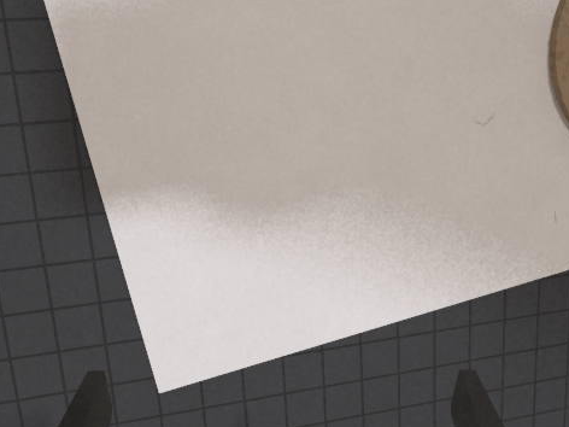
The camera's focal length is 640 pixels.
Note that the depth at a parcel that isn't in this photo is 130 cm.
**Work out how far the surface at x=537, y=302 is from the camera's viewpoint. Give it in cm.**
26.8 cm

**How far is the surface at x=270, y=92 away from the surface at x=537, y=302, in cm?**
14.4 cm

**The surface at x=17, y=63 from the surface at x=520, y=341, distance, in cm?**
22 cm

